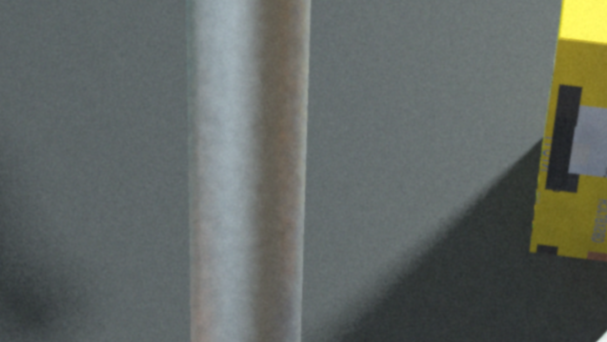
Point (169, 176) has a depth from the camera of 155.4 centimetres.
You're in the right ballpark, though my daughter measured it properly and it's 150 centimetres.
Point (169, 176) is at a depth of 150 centimetres.
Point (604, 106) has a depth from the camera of 135.5 centimetres.
